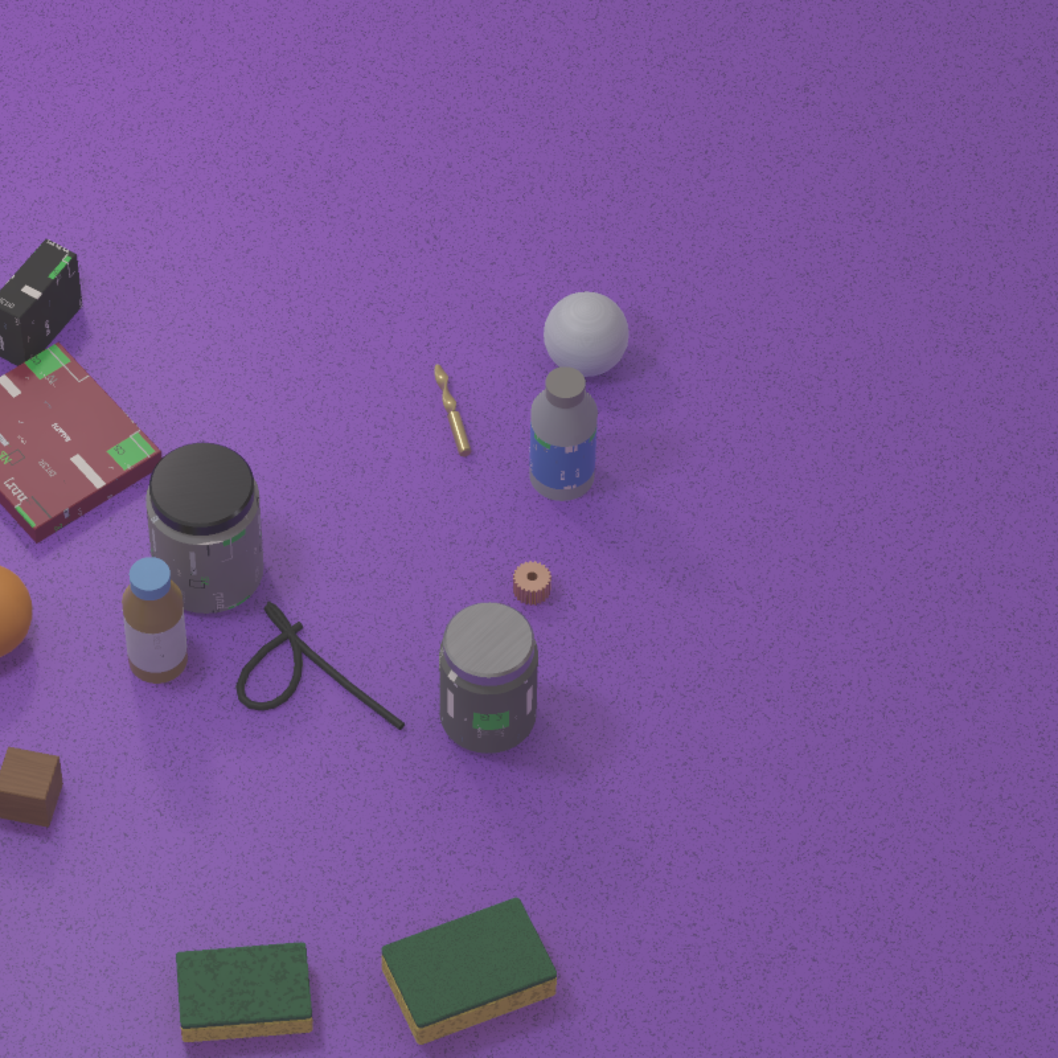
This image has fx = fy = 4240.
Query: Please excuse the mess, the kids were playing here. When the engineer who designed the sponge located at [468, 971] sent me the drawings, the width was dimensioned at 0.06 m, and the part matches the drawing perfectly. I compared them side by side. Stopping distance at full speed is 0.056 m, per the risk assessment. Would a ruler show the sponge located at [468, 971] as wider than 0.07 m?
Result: No.
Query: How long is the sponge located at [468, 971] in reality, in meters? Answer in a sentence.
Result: It's 0.09 m long.
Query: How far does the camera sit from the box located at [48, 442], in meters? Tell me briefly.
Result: Depth: 2.58 m.
